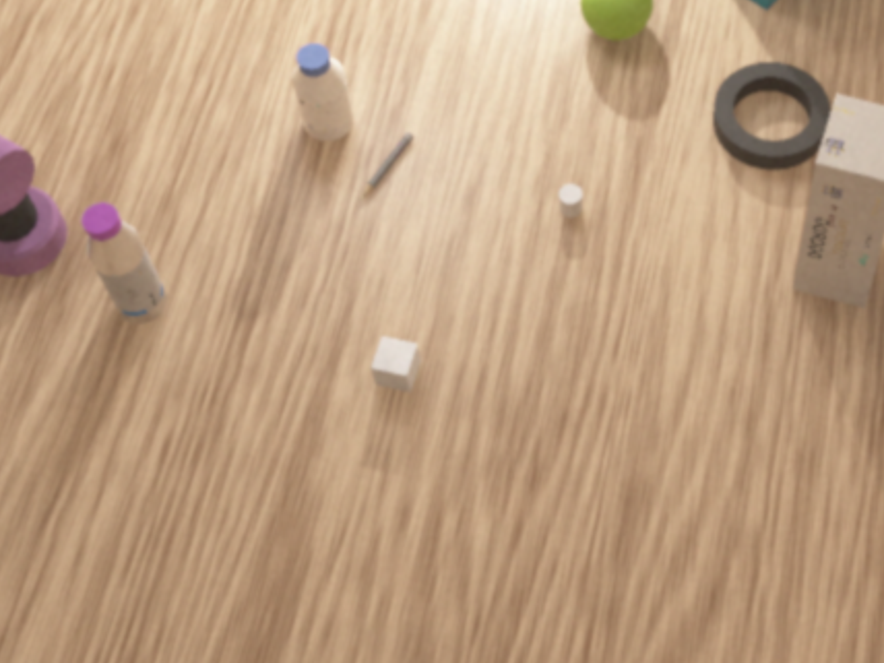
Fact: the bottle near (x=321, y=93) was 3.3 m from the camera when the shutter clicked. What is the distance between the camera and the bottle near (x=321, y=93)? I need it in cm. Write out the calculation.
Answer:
Distance: about 330.0 cm (from the question)
No estimate is needed, so the answer is 330.0 cm.
